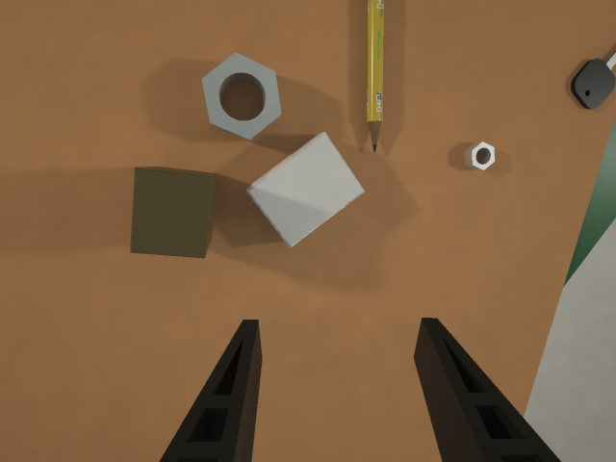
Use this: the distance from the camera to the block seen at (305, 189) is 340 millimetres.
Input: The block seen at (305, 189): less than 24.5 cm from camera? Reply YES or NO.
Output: NO
